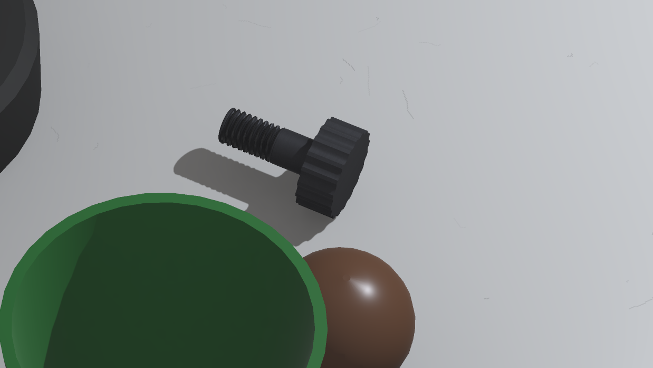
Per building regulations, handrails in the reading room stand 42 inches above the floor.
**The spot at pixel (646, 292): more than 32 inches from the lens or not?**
No.

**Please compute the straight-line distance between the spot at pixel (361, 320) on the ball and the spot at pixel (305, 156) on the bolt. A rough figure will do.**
~3 inches.

